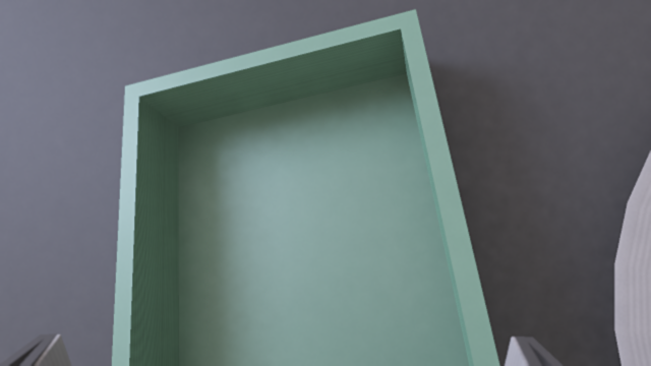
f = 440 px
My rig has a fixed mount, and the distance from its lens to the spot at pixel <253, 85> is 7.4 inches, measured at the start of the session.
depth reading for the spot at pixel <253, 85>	7.4 inches
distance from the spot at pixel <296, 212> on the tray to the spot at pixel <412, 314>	2.4 inches
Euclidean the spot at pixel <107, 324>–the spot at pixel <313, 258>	3.8 inches
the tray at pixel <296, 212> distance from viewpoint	7.3 inches
